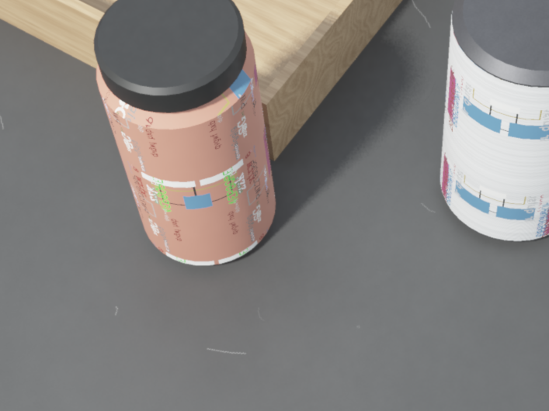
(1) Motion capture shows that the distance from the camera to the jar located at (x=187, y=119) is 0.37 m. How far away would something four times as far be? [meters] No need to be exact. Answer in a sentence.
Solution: Going by the figure you gave, it's 1.48 m.
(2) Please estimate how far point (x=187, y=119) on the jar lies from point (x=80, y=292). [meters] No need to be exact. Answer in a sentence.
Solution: The distance from point (x=187, y=119) on the jar to point (x=80, y=292) is 0.11 m.
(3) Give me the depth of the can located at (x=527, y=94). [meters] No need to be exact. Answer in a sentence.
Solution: Relative to the camera, the can located at (x=527, y=94) sits at a depth of 0.37 m.
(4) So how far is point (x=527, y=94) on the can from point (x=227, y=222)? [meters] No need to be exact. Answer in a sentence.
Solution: A string stretched from point (x=527, y=94) on the can to point (x=227, y=222) would measure 0.12 m.
